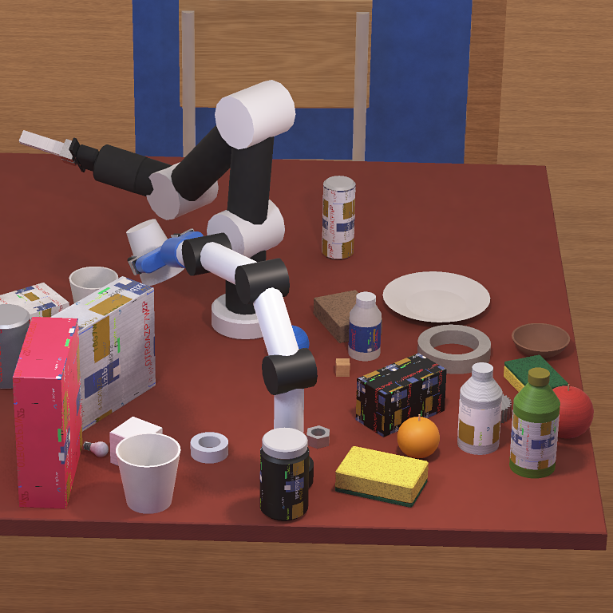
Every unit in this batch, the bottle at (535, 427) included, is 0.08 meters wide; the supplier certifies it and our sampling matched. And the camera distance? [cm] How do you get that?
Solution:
Actual size = 8.0 cm (given)
Edge pixels: (512, 421), (558, 424)
Size in the image = sqrt((558 - 512)^2 + (424 - 421)^2) = 46 px
Focal length: about 2300 px
Depth = focal length * actual size / size in the image = 2300 * 8.0 / 46 = 400.0 cm
